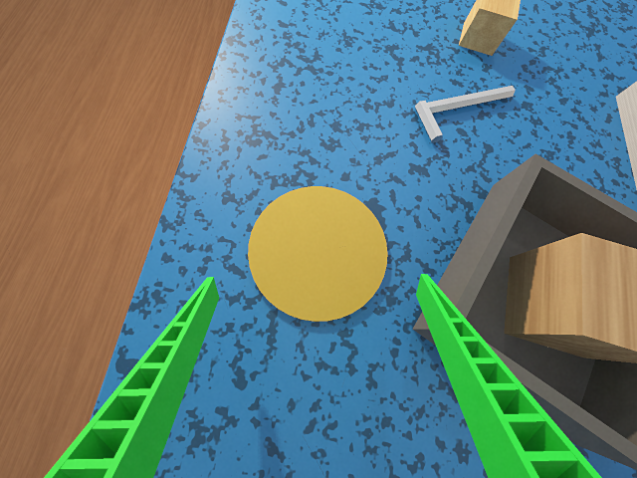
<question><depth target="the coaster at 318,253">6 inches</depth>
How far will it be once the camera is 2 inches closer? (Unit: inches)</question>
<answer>4 inches</answer>
